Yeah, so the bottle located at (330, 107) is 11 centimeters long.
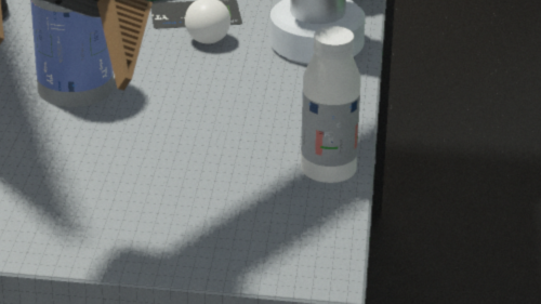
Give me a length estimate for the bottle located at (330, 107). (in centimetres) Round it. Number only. 11
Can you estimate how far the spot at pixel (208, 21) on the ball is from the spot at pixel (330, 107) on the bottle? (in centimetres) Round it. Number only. 21
